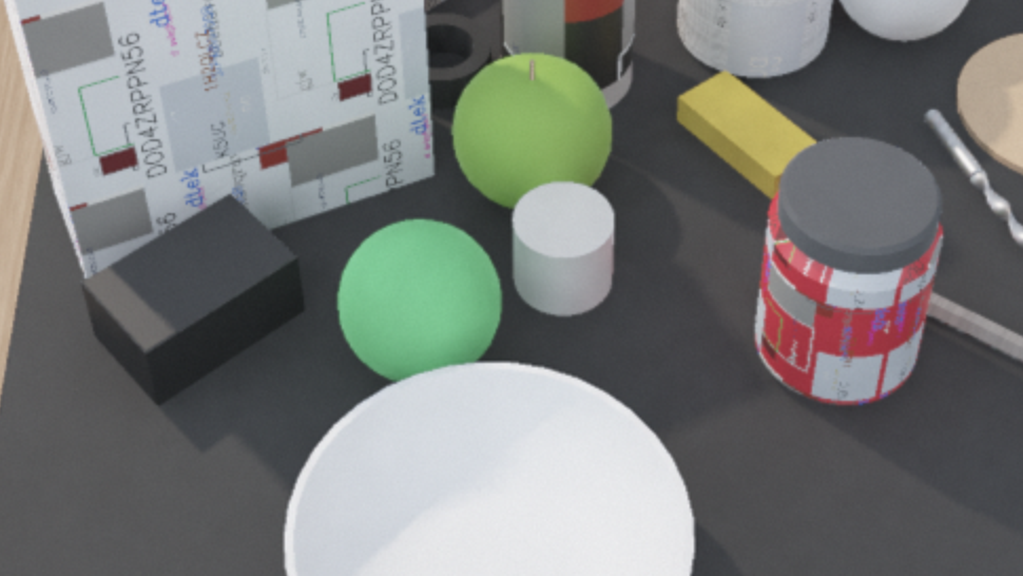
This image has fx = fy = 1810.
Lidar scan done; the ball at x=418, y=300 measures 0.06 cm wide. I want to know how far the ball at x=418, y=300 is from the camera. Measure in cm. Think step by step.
0.06 cm can't be right, so I'll go by the picture.
Actual size ≈ 6.4 cm
Edge pixels: (341, 316), (497, 277)
Size in the image = √((497 - 341)² + (316 - 277)²) = 161 px
Depth = focal length · actual size / size in the image = 1810 · 6.4 / 161 = 72.0 cm
